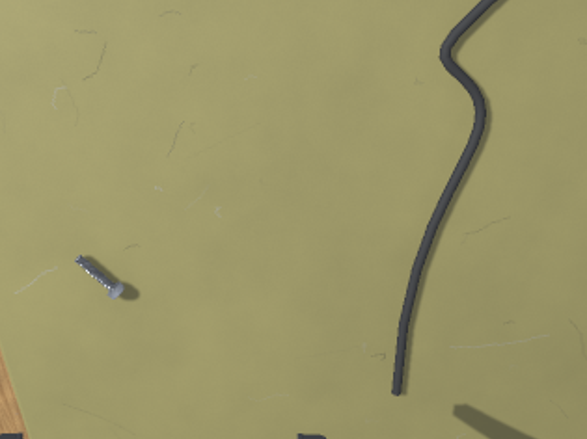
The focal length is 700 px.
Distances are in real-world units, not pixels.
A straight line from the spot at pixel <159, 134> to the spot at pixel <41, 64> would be 2.1in long.
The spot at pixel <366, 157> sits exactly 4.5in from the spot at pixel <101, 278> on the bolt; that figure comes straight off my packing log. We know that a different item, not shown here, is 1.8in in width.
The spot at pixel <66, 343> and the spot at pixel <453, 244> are 6.5in apart.
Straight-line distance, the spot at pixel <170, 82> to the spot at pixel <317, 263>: 3.7in.
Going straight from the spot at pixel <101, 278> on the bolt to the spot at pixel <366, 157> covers 4.5in.
